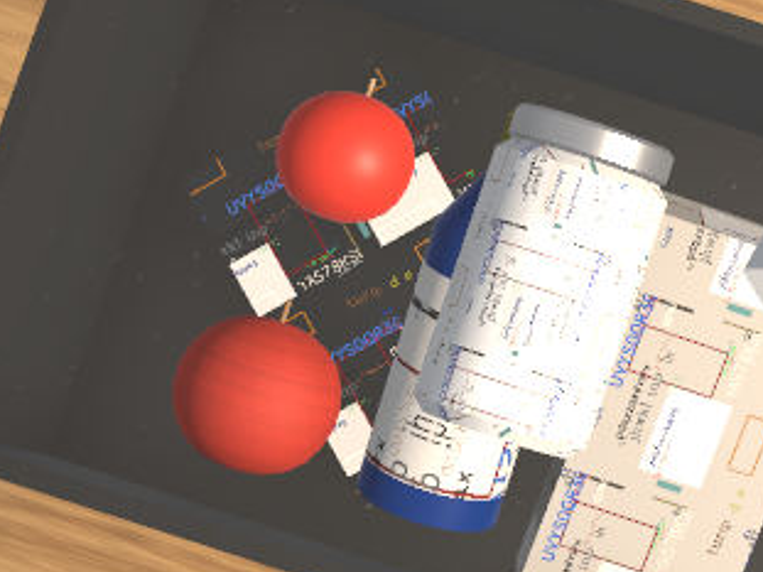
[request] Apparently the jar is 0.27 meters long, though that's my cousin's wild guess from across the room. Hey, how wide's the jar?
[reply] 0.072 meters
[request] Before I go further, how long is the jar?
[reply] 0.131 meters
